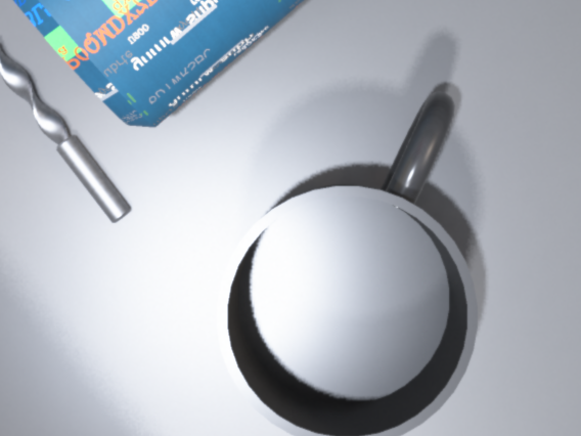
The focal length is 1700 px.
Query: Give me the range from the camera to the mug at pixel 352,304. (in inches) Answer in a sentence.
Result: Seen from the camera, the mug at pixel 352,304 lies at a depth of 23 in.
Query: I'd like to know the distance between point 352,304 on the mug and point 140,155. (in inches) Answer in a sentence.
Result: The distance from point 352,304 on the mug to point 140,155 is 4 in.
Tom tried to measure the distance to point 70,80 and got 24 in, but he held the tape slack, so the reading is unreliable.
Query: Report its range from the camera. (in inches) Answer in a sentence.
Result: The depth of point 70,80 is 23 in.
